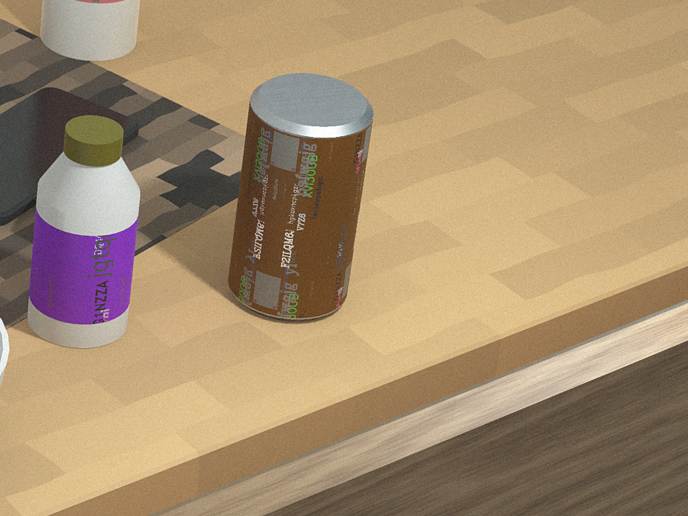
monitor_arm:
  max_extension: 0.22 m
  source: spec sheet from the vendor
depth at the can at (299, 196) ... 1.55 m
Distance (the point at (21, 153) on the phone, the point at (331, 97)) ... 0.23 m
